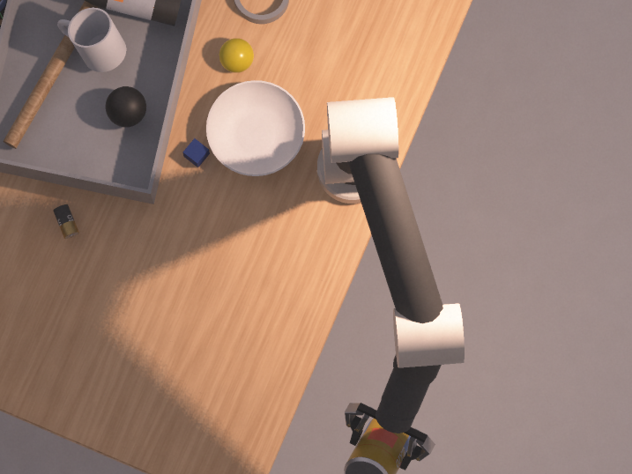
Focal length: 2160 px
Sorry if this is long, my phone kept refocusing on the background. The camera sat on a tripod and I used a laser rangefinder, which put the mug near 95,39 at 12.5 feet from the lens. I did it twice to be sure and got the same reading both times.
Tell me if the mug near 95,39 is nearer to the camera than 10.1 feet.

no

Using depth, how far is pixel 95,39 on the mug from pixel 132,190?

~1 foot

